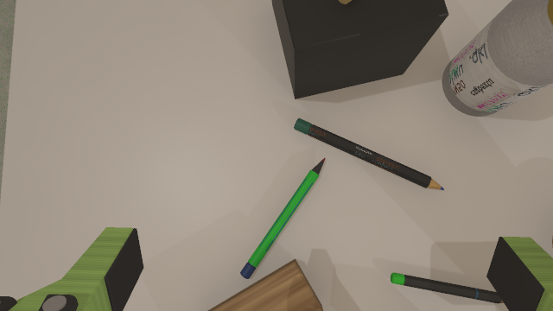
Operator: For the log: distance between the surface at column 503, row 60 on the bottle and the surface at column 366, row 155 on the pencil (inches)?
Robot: ~4.4 inches
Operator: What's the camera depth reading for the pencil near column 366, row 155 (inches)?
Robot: ~11.7 inches
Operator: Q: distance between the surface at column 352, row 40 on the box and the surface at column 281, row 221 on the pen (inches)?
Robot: ~5.6 inches
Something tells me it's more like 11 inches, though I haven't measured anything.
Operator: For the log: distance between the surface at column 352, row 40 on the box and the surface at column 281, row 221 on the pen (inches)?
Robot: ~5.6 inches
